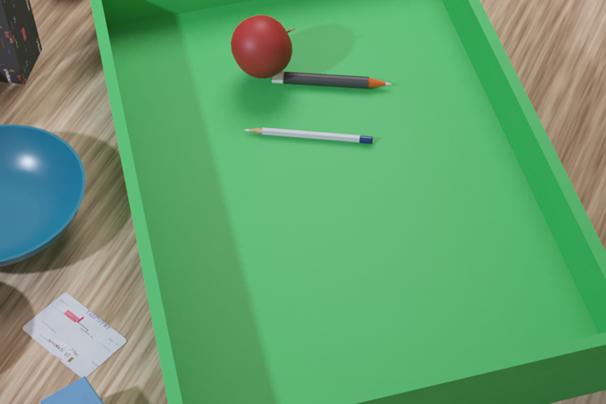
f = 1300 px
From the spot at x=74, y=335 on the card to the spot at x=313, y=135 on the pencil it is 321 millimetres.
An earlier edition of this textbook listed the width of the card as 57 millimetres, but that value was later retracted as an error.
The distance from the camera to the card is 1195 millimetres.
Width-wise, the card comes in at 54 millimetres.
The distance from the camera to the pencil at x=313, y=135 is 1345 millimetres.
